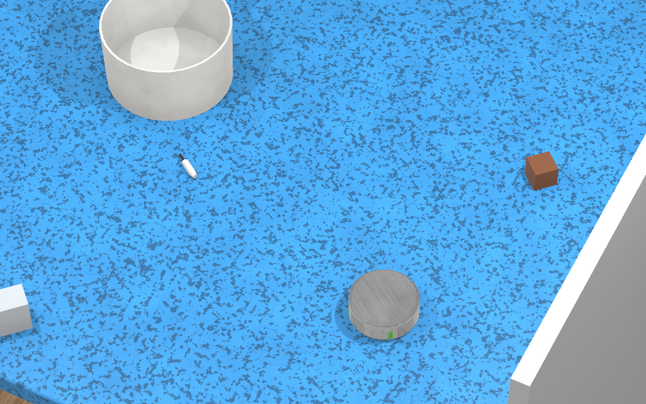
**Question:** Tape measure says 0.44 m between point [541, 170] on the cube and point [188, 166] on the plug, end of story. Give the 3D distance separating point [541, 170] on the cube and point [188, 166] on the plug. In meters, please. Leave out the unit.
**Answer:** 0.44

